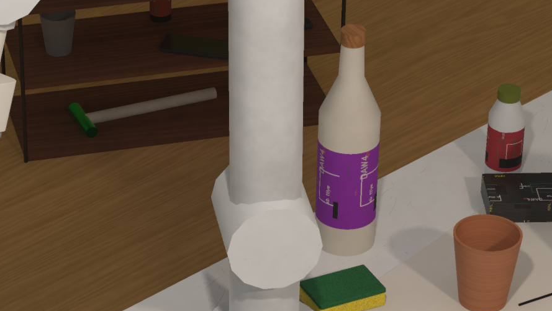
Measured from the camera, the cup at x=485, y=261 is 2.64 meters away.
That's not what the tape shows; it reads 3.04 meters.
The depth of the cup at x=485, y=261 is 3.04 meters.
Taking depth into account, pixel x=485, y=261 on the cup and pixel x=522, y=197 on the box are 0.28 meters apart.
